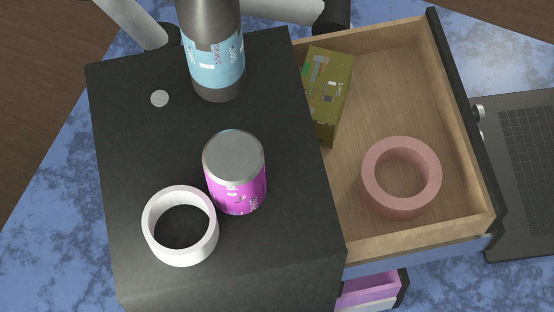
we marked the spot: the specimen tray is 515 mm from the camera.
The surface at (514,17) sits 2590 mm from the camera.
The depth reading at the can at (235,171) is 927 mm.
